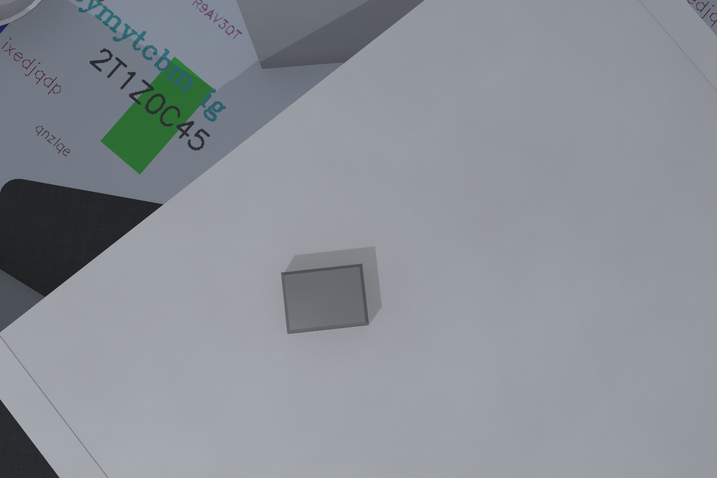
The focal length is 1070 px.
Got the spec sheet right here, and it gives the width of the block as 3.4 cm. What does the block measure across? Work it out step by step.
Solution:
Actual span: about 3.4 cm (given)
Answer: 3.4 cm
